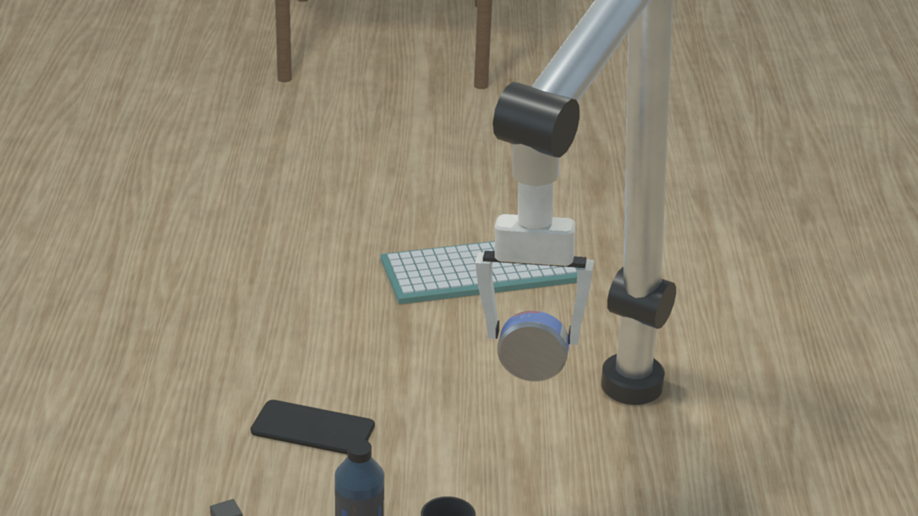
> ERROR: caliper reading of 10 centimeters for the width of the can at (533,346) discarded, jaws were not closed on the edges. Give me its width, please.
Approximately 8 centimeters.
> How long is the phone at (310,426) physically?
About 16 centimeters, I think.
